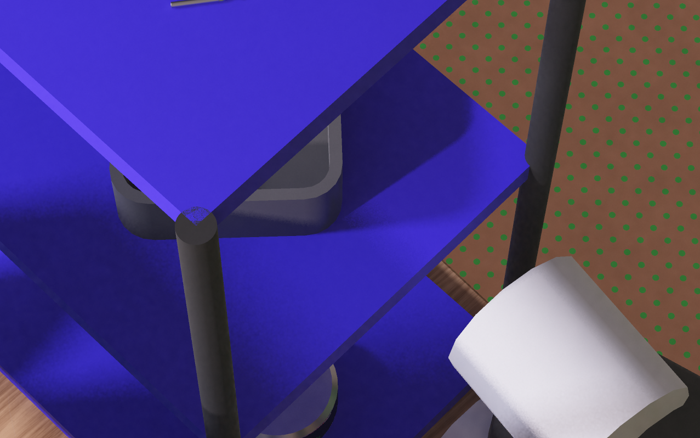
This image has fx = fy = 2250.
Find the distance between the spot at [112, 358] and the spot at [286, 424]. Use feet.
The segment joining the spot at [112, 358] and the spot at [286, 424] has a length of 0.5 ft.

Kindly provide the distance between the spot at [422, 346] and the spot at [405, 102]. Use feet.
The vector from the spot at [422, 346] to the spot at [405, 102] has a length of 1 ft.

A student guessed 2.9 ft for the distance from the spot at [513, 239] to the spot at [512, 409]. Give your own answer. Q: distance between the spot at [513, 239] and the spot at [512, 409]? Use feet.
The Euclidean distance from the spot at [513, 239] to the spot at [512, 409] measures 0.7 ft.

